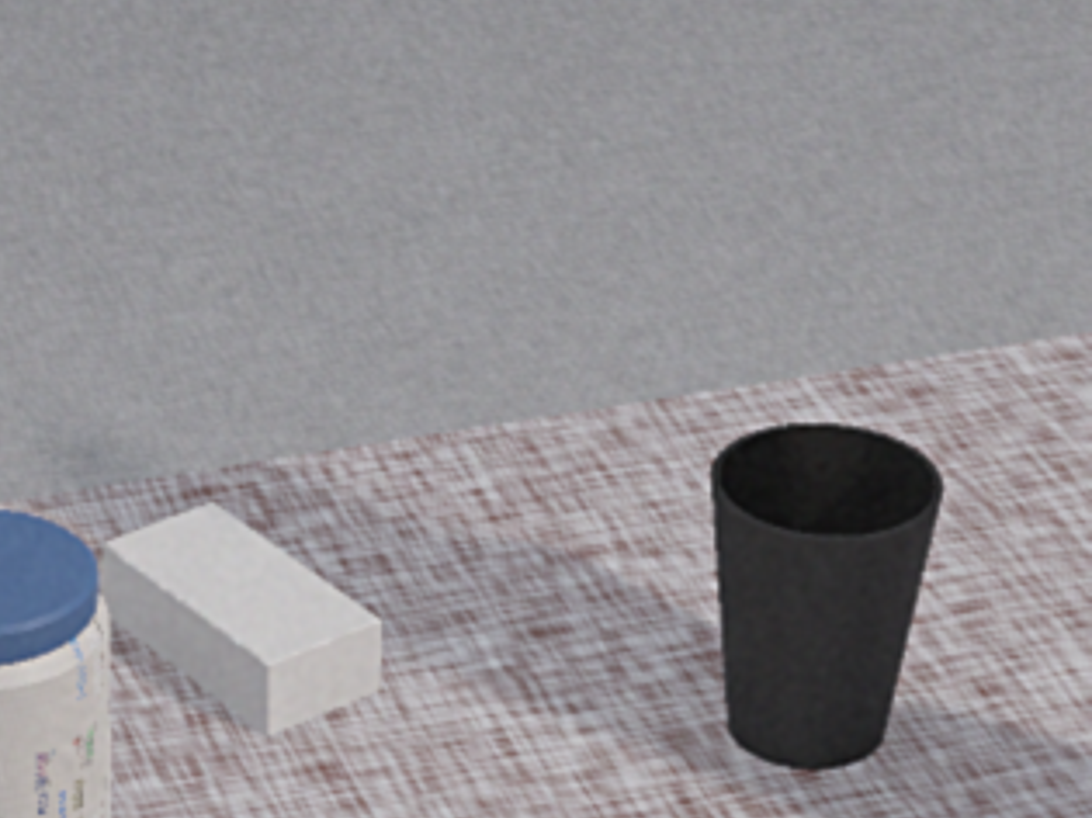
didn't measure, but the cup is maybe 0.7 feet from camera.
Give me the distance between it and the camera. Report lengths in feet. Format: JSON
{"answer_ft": 5.3}

